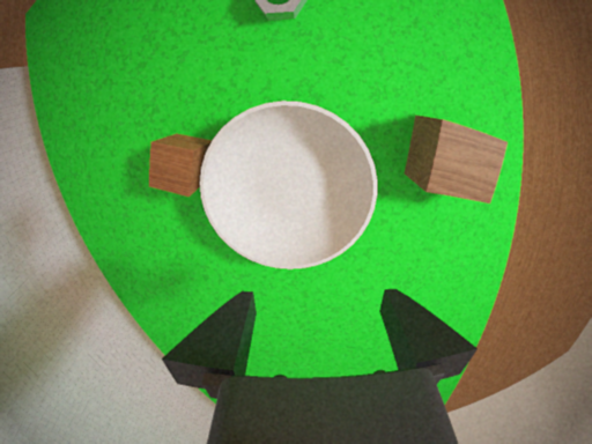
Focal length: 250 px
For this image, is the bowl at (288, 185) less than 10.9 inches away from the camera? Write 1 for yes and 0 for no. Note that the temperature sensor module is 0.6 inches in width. 1
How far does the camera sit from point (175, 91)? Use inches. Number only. 7.7
